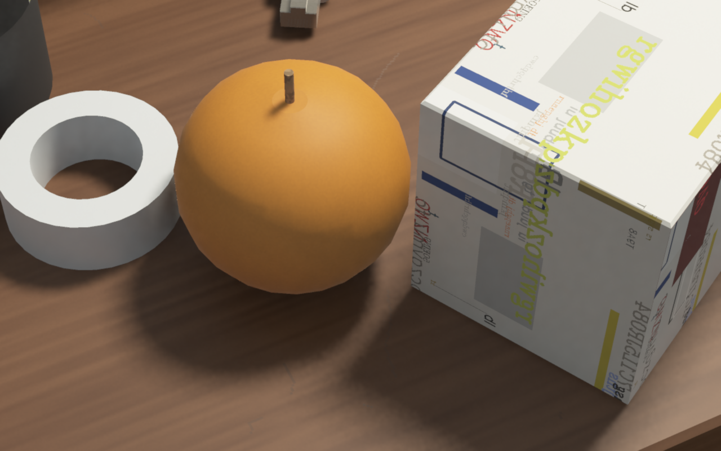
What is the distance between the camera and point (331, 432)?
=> 0.419 metres
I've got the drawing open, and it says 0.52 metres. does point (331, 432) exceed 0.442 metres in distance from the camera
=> Yes
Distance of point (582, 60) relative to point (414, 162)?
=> 0.113 metres
